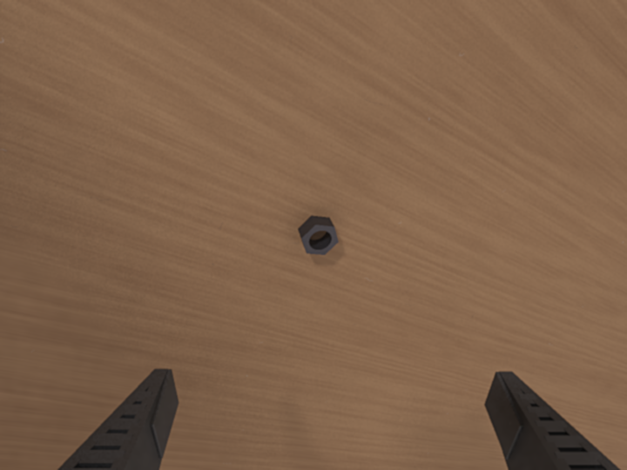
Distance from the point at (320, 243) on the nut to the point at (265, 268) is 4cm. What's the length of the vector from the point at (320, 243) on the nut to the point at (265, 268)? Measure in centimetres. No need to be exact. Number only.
4
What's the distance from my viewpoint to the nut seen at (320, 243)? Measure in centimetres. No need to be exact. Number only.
28
